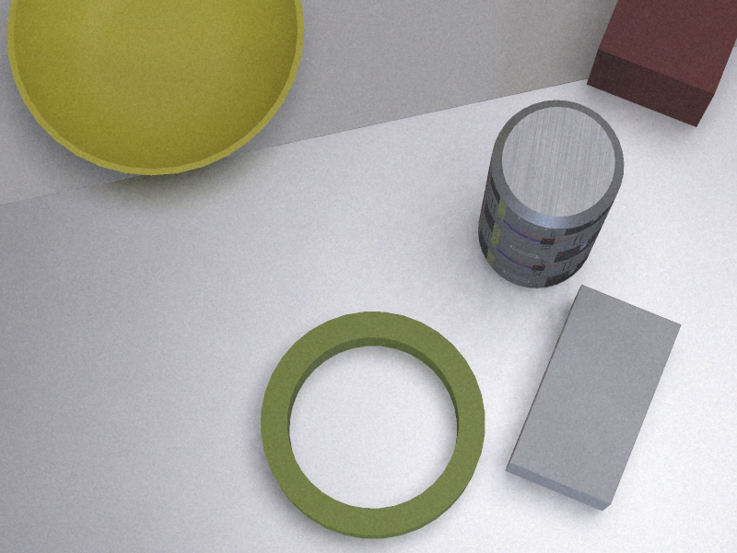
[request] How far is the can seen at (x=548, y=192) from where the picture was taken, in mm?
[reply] approx. 813 mm
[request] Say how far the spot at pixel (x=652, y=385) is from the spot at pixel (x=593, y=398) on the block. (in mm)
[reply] approx. 26 mm
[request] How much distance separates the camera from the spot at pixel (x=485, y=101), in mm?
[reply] approx. 960 mm
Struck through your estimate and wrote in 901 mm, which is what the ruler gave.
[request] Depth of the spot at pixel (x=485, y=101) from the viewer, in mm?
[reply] 901 mm
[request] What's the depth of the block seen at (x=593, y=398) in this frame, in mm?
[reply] approx. 840 mm
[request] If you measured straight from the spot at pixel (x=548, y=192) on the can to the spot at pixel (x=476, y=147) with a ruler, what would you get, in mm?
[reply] approx. 137 mm
